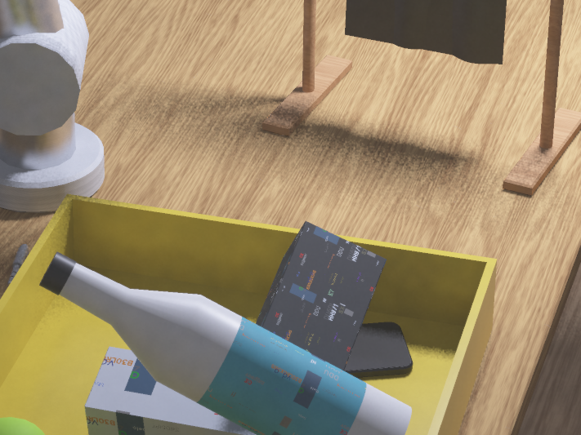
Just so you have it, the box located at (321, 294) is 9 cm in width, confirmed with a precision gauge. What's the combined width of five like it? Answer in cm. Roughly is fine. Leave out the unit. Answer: 45
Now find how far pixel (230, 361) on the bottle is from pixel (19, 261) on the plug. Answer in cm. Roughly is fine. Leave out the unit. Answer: 51
